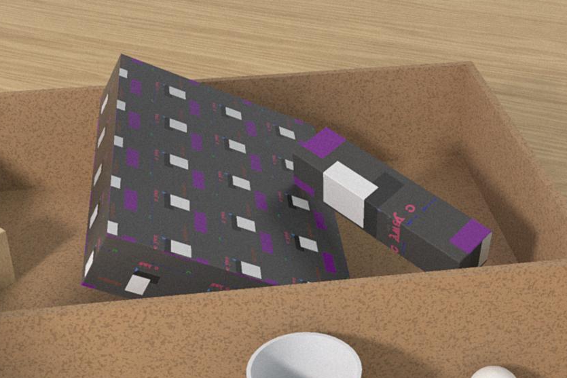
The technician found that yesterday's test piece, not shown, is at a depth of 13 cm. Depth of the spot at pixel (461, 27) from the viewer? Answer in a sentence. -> The camera is separated from the spot at pixel (461, 27) by 150.4 cm.
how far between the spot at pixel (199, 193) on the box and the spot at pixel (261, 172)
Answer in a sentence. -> The distance from the spot at pixel (199, 193) on the box to the spot at pixel (261, 172) is 9.1 cm.
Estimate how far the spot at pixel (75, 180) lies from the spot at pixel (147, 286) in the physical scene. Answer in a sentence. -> Going straight from the spot at pixel (147, 286) to the spot at pixel (75, 180) covers 38.6 cm.
